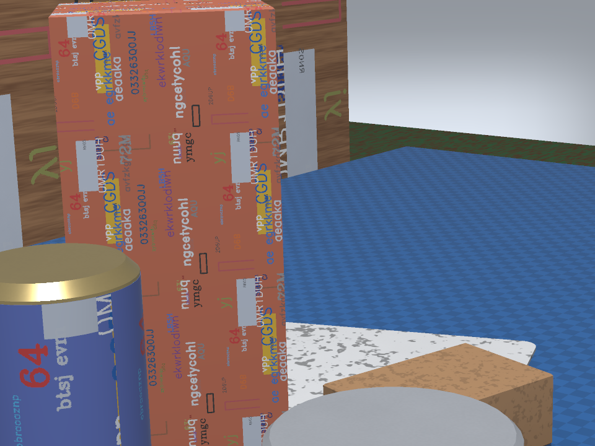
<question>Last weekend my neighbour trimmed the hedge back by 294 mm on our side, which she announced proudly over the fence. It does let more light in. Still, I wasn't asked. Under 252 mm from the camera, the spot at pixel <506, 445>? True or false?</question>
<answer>false</answer>
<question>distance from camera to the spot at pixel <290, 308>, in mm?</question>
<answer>approx. 775 mm</answer>
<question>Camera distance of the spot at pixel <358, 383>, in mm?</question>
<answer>approx. 549 mm</answer>
